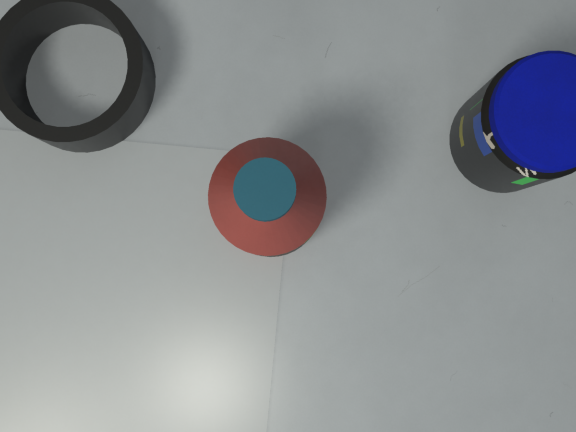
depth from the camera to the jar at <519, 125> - 0.44m
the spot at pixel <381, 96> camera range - 0.56m
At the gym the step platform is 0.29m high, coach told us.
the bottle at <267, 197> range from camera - 0.4m
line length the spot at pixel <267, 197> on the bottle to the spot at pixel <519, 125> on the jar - 0.14m
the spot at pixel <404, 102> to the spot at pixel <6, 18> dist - 0.25m
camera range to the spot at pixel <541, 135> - 0.44m
